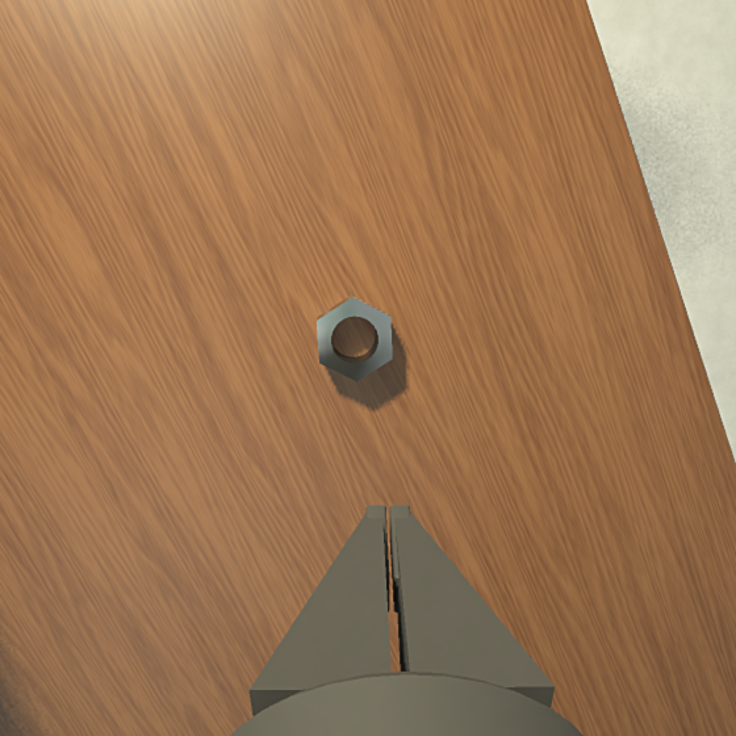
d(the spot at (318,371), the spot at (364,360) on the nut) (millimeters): 32
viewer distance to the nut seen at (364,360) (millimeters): 304
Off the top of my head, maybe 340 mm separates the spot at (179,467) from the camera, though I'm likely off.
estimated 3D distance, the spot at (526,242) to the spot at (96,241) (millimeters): 229
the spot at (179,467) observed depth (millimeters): 328
